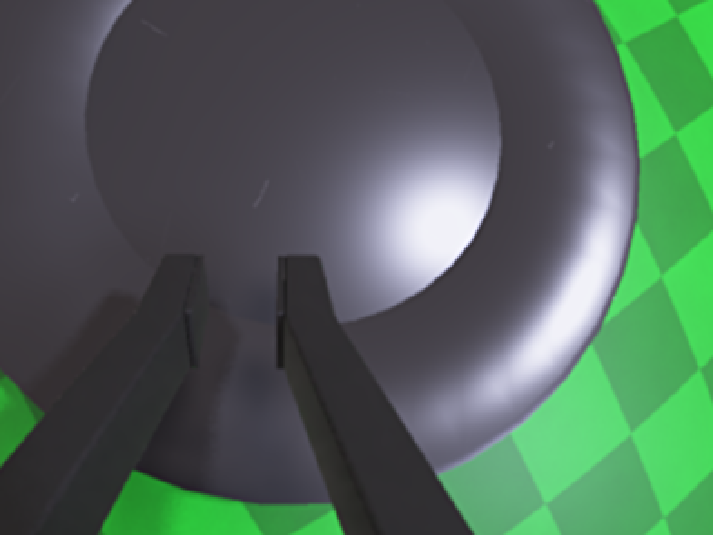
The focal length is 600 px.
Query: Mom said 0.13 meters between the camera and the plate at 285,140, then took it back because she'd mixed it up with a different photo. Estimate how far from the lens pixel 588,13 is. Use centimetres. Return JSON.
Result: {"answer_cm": 18.9}
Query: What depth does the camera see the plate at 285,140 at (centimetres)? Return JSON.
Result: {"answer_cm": 17.2}
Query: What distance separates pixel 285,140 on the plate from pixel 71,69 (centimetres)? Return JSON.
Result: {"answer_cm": 6.8}
